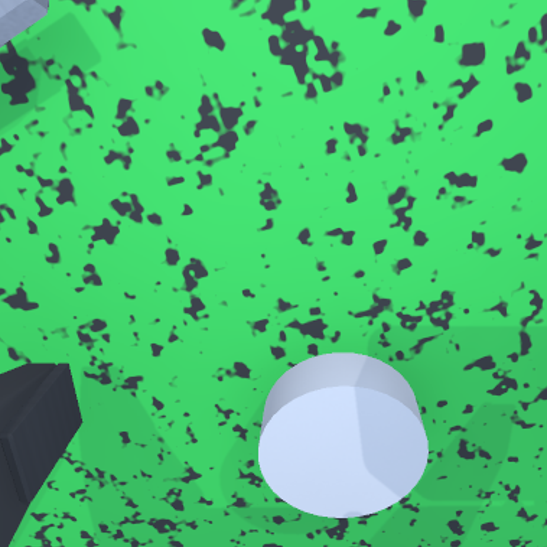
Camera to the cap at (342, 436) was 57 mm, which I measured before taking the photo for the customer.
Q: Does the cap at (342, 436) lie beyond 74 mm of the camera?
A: No
